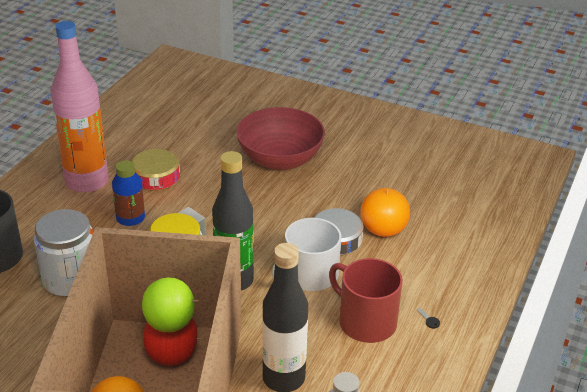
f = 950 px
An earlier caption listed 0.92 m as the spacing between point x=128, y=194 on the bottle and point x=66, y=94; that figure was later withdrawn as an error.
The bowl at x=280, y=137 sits 1.77 m from the camera.
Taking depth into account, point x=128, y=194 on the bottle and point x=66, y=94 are 0.19 m apart.
